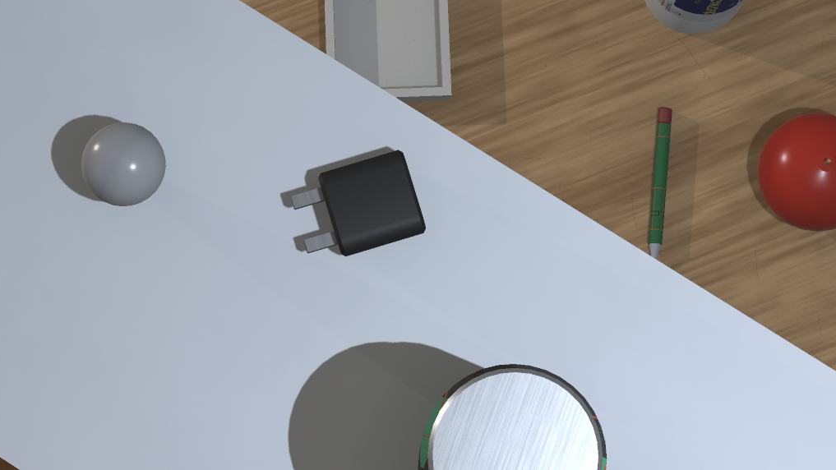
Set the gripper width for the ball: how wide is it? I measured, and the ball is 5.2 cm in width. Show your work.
True span ≈ 5.2 cm (your figure)
So the width is 5.2 cm.
